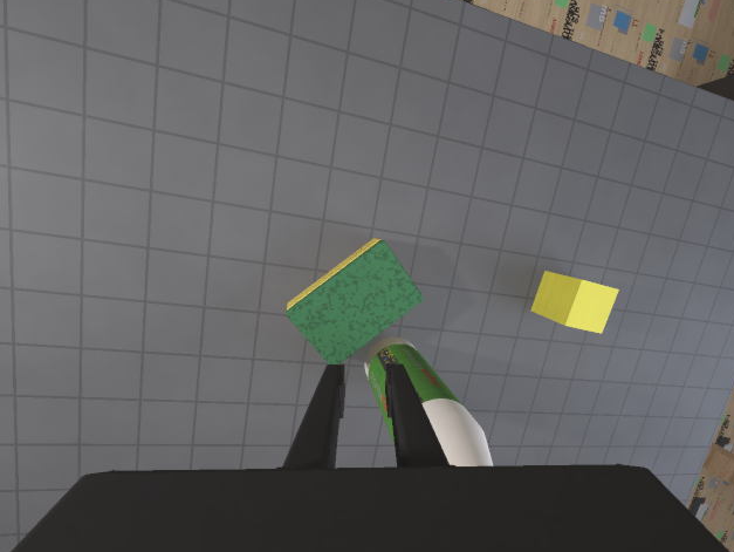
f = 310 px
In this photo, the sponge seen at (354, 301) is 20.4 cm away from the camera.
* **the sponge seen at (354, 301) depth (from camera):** 20.4 cm
